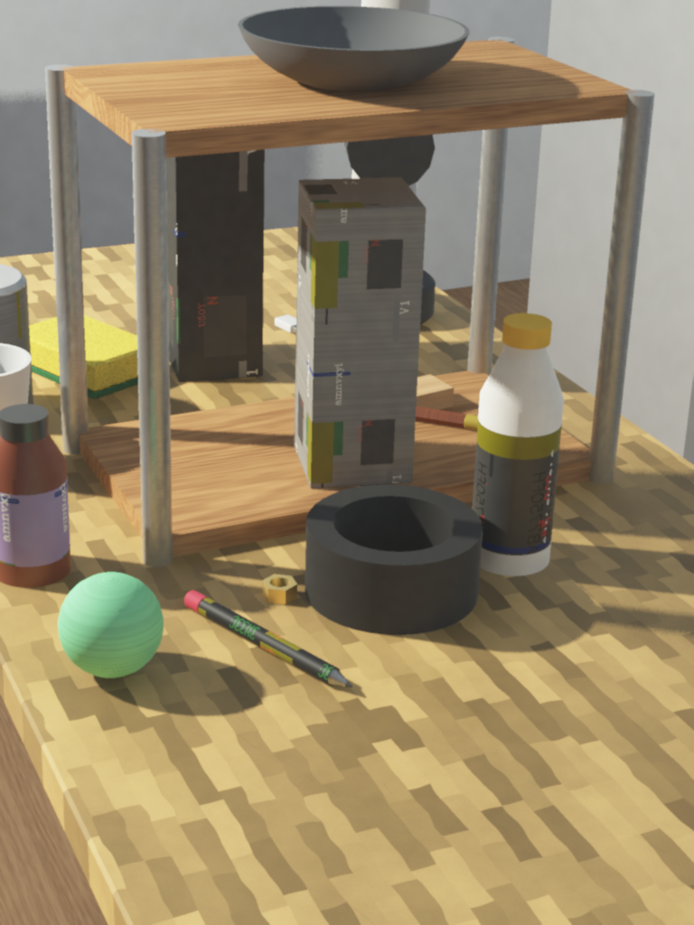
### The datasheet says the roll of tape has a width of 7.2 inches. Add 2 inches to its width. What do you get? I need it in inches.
That comes to 9.2 inches.

